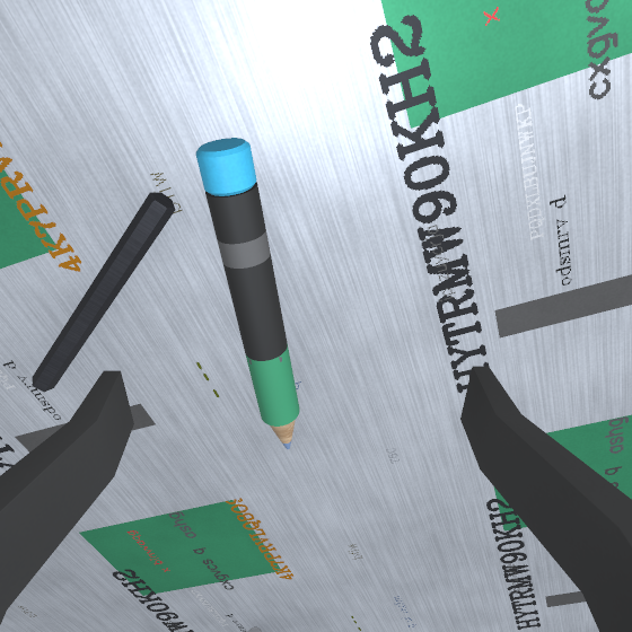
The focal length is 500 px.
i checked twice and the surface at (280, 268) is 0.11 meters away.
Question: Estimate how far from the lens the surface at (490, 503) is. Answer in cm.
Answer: 15.5

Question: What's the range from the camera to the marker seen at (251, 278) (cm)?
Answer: 10

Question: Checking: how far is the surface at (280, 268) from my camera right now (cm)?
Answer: 11

